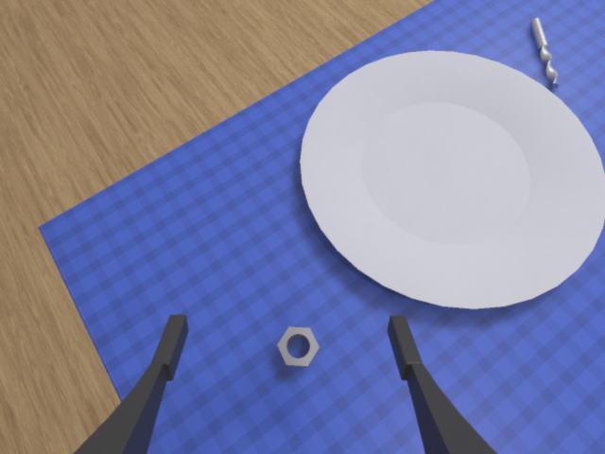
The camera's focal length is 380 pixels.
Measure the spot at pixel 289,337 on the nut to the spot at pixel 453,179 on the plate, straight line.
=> 19.1 centimetres.
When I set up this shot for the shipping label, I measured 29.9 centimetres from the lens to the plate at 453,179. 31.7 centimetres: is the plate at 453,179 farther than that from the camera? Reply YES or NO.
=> NO.
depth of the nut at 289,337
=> 24.6 centimetres.
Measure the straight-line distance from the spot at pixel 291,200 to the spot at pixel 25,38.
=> 188.6 centimetres.
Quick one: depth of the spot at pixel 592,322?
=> 25.7 centimetres.
